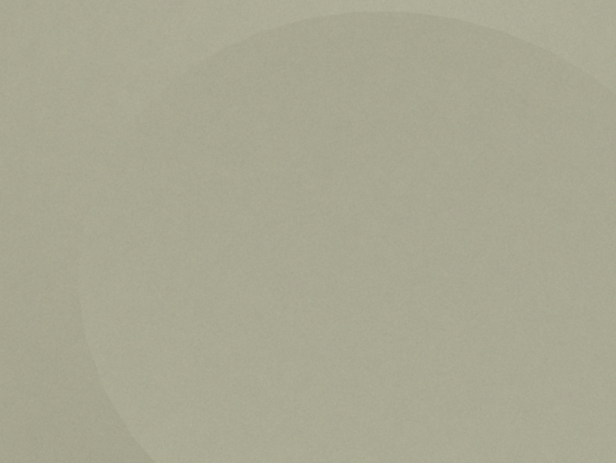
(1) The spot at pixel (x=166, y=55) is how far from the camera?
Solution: It's roughly 0.315 metres from the lens.
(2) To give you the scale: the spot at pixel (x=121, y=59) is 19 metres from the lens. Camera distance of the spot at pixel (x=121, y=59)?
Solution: Roughly 0.311 metres. The 19 metres figure must have the wrong number or unit.
